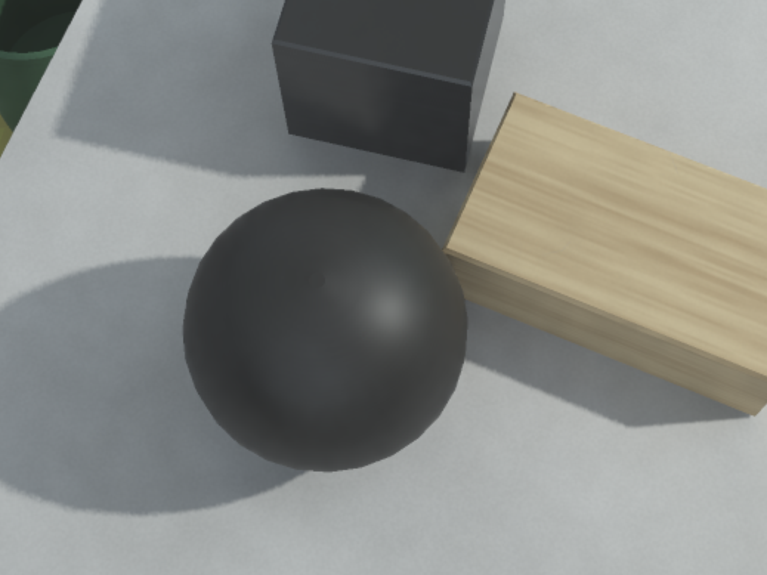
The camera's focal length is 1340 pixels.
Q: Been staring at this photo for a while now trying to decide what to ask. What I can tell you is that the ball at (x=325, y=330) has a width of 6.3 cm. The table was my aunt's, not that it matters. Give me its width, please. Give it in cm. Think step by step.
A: True size ≈ 6.3 cm (your figure)
There's nothing to calculate: the width is 6.3 cm.
